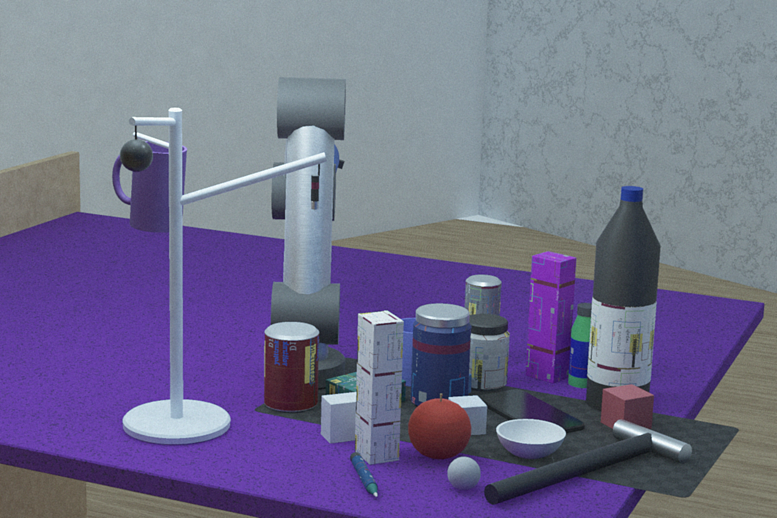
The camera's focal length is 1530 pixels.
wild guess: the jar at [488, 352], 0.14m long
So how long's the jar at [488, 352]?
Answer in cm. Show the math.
Depth ≈ 219.5 cm
Edges: (489, 314), (489, 390)
Size in the image = 390 - 314 = 76 px
Physical size = depth · size in the image / focal length = 219.5 · 76 / 1530 = 10.9 cm
